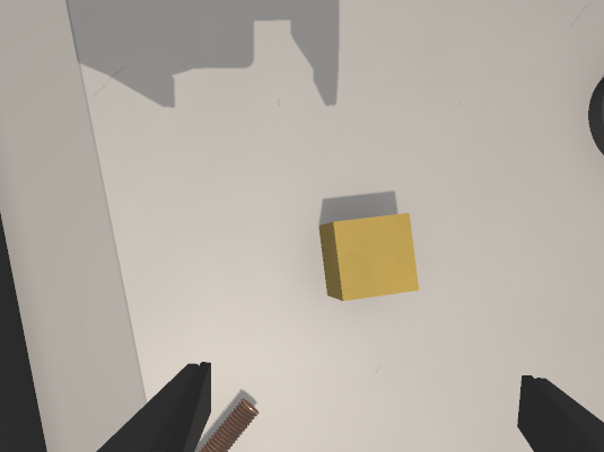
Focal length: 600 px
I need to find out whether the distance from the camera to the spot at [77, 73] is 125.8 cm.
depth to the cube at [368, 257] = 39.2 cm.
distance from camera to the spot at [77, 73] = 129.2 cm.
